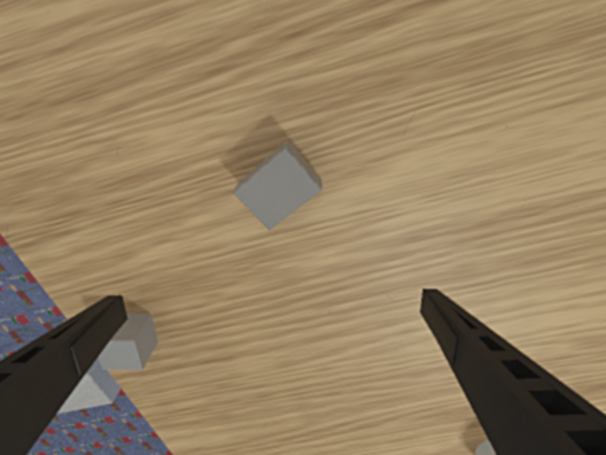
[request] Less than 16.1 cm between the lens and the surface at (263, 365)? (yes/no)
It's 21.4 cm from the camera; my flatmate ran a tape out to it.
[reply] no
